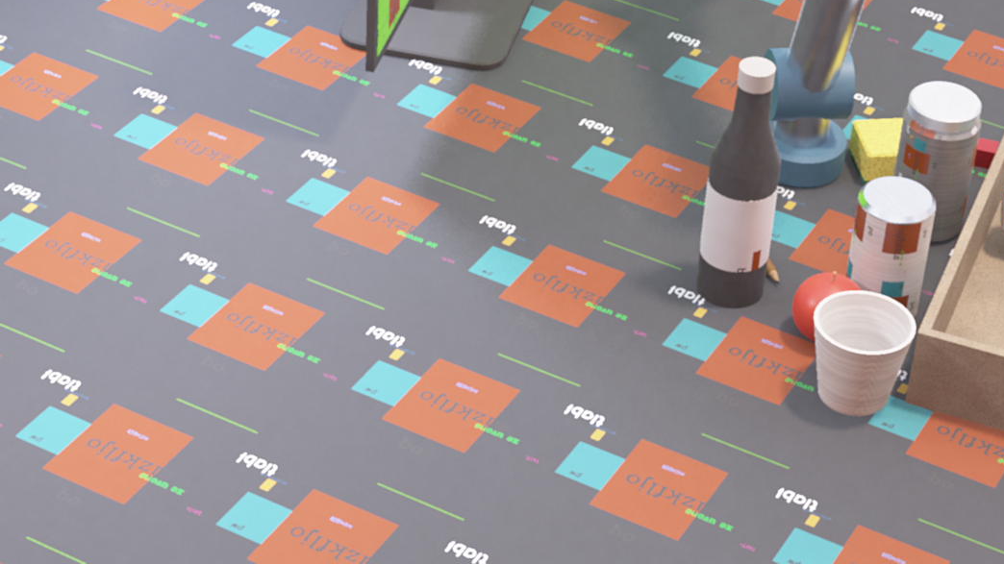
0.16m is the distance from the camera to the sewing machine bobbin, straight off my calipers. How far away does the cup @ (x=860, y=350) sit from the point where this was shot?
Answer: 2.09m
